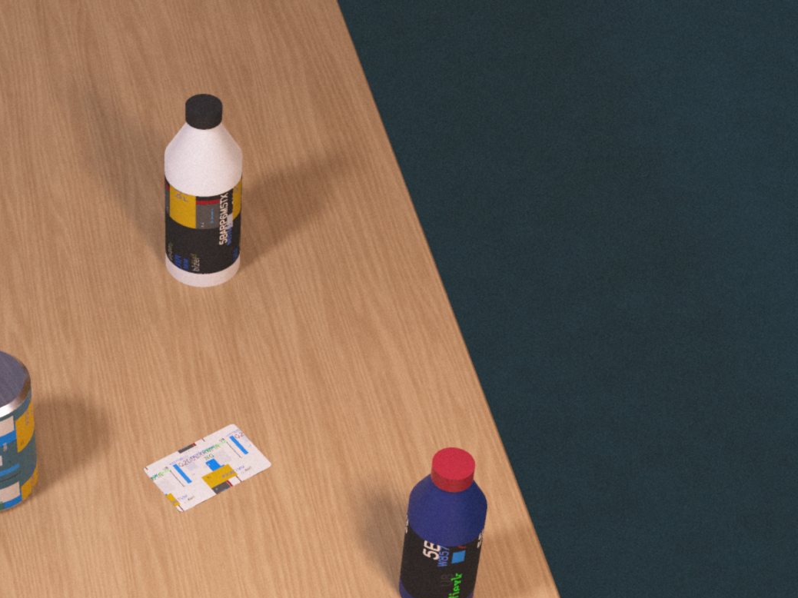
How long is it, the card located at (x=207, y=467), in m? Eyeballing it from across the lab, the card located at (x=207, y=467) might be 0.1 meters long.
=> 0.08
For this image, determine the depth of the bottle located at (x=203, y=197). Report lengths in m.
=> 1.63
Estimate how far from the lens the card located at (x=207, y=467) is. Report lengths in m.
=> 1.56
